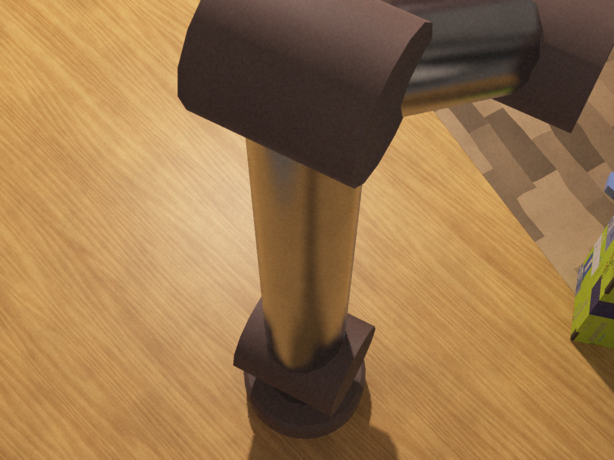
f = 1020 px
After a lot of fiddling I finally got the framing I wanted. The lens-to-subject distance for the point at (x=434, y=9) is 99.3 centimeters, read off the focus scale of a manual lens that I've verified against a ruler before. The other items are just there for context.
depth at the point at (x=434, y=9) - 99.3 centimeters.
